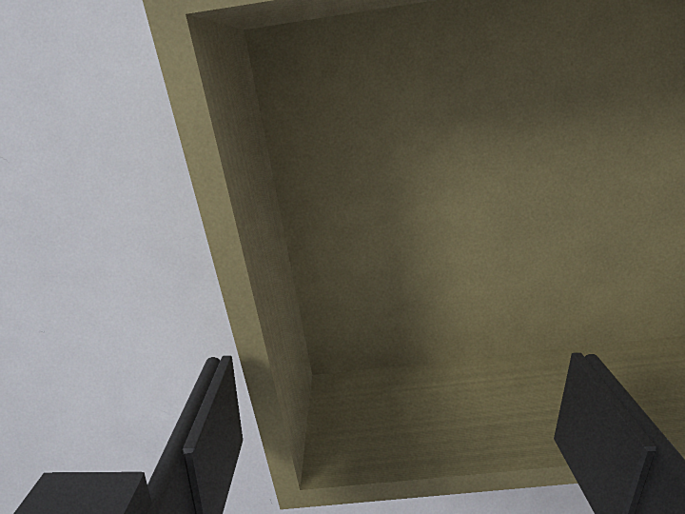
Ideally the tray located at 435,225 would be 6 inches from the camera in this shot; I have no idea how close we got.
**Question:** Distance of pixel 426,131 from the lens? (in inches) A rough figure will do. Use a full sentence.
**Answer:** Relative to the camera, pixel 426,131 sits at a depth of 5 inches.

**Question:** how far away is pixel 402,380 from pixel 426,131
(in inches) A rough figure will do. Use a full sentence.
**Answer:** In the real scene, pixel 426,131 and pixel 402,380 are separated by 3 inches, point to point.

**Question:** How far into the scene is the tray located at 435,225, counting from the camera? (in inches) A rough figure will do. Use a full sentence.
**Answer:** The scene depth at the tray located at 435,225 is 5 inches.

